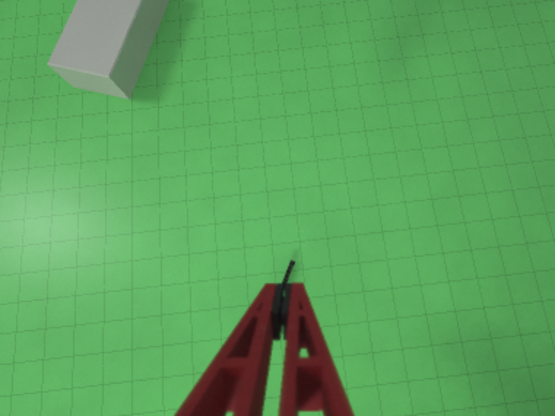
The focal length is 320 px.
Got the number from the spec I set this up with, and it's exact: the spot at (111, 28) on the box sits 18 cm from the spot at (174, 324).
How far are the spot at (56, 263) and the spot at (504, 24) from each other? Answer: 32.3 cm
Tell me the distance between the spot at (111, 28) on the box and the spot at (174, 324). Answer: 18 cm
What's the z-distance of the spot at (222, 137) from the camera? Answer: 20.9 cm
